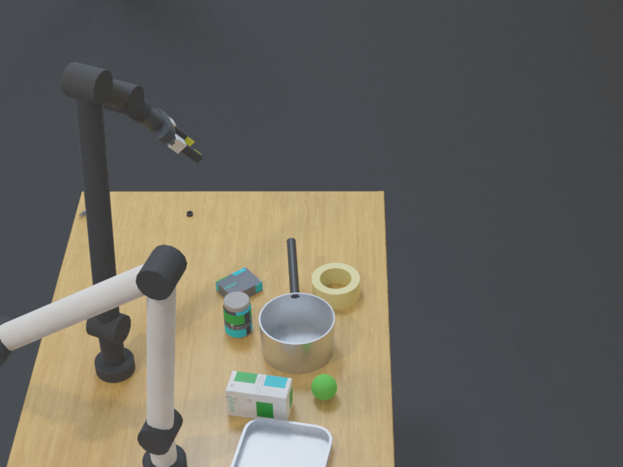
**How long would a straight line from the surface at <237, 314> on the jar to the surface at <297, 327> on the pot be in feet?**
0.5

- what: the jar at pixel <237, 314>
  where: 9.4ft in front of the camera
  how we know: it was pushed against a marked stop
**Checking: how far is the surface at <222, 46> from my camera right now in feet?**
17.9

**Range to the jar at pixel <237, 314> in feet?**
9.4

